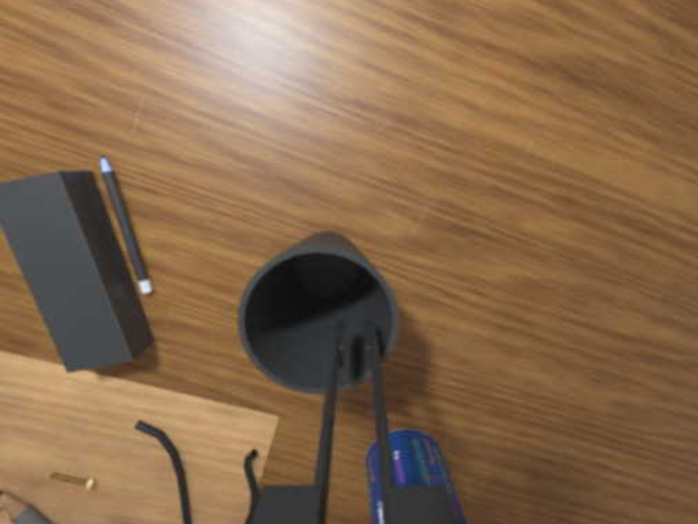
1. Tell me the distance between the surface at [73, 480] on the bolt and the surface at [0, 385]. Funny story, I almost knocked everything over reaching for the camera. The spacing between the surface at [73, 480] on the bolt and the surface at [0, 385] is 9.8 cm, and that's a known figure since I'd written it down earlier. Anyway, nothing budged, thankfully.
9.8 cm
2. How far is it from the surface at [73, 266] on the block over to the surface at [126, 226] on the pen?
Approximately 3.9 cm
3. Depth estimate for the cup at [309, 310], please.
Approximately 23.7 cm
